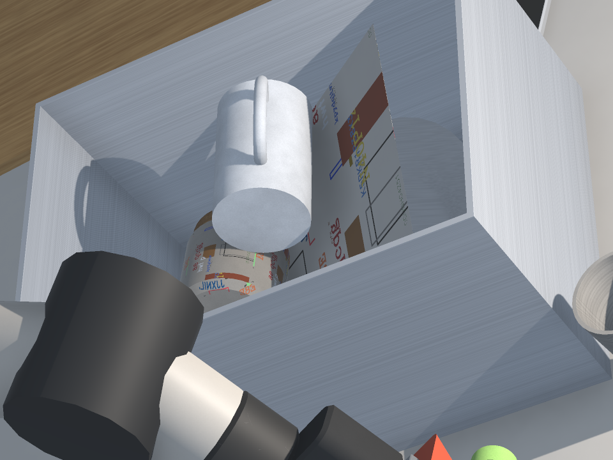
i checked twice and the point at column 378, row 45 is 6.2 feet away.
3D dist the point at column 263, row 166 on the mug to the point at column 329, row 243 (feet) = 0.3
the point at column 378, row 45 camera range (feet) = 6.2
